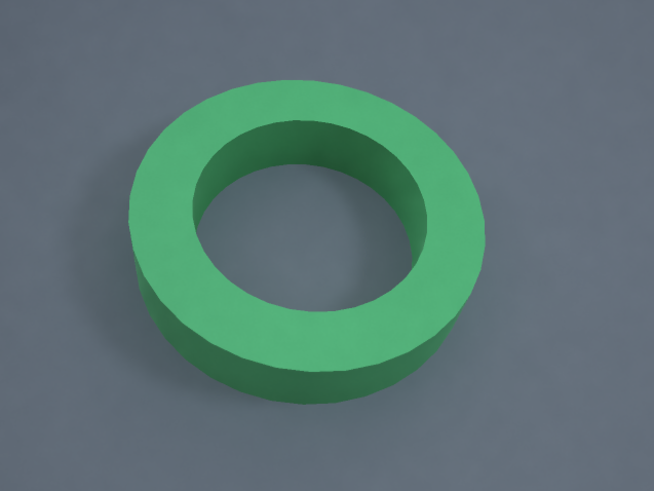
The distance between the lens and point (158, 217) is 25 centimeters.
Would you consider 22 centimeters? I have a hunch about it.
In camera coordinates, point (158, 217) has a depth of 25 centimeters.
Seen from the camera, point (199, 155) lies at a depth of 26 centimeters.
